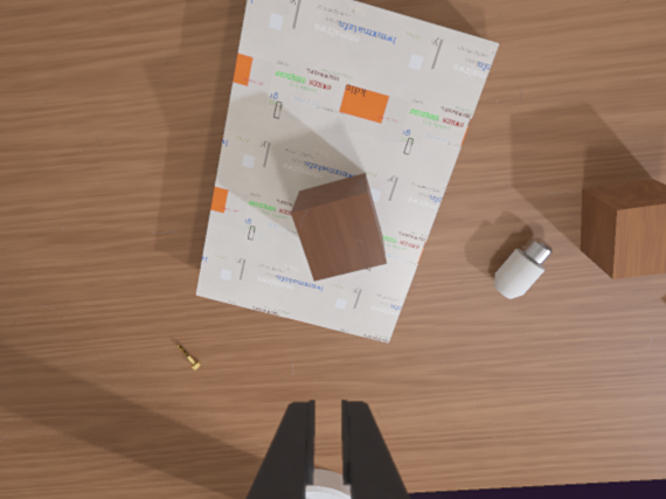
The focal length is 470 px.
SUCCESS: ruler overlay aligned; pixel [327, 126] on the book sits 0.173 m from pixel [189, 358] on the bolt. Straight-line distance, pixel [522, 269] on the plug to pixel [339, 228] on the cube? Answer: 0.11 m
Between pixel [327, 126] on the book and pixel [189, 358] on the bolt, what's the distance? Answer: 0.173 m
